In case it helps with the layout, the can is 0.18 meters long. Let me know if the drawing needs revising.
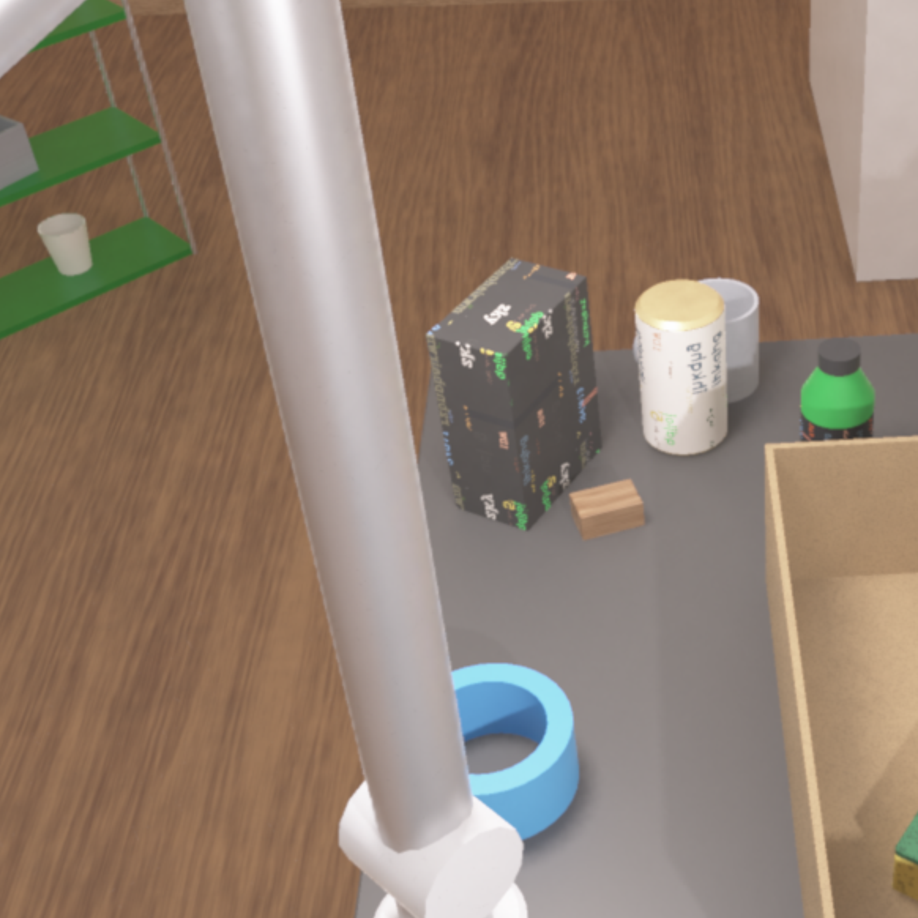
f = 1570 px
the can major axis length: 0.18 meters
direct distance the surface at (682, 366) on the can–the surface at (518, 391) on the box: 0.187 meters
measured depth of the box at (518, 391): 1.473 meters
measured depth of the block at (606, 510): 1.545 meters
